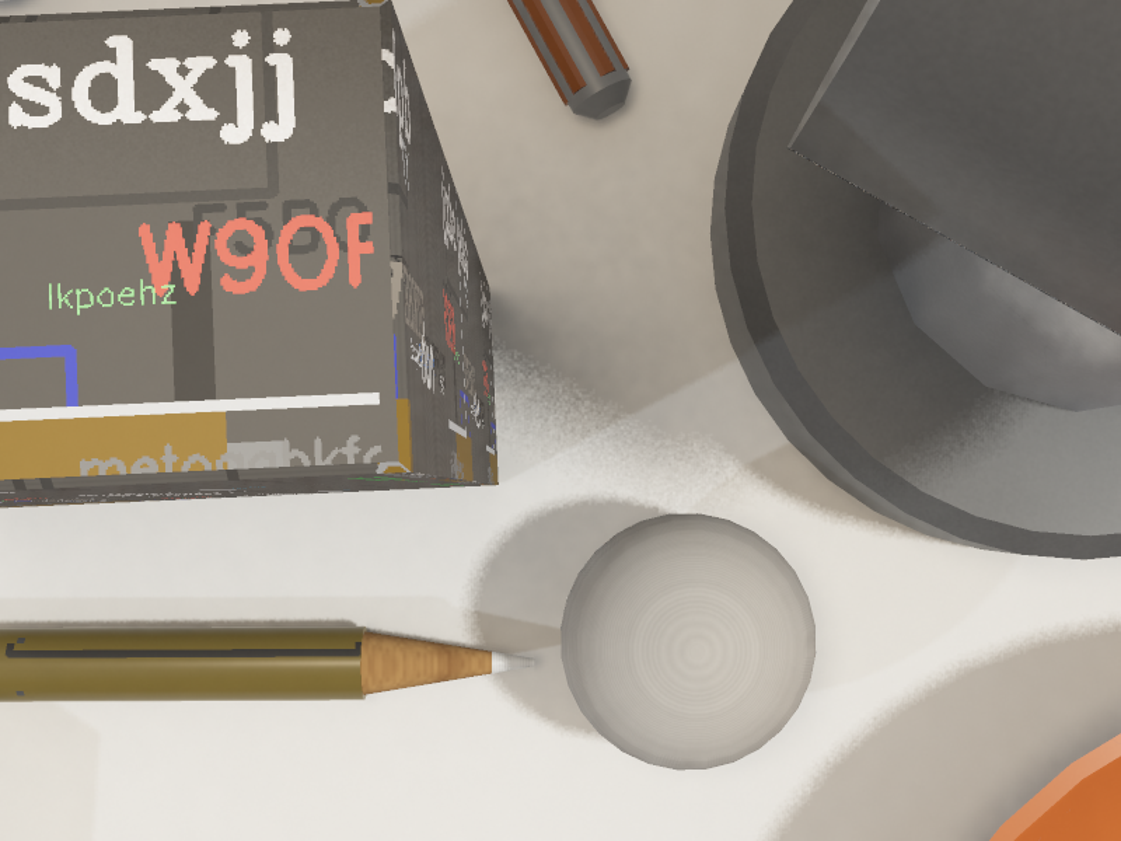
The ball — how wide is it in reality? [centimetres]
4.1 centimeters
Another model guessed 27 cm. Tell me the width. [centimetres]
4.1 centimeters
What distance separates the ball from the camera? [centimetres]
26.2 centimeters
